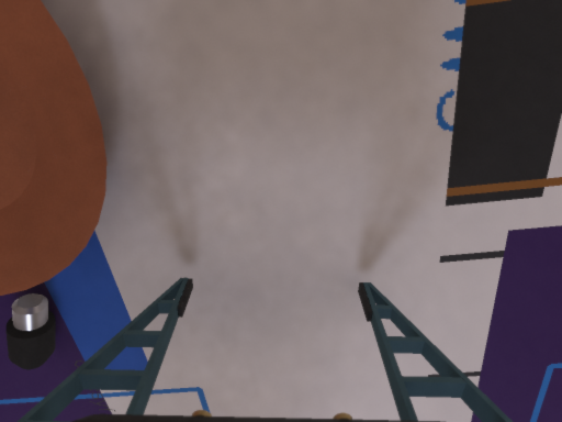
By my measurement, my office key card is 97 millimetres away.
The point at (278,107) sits 130 millimetres from the camera.
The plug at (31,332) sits 163 millimetres from the camera.
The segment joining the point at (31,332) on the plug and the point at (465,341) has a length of 214 millimetres.
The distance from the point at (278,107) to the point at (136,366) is 161 millimetres.
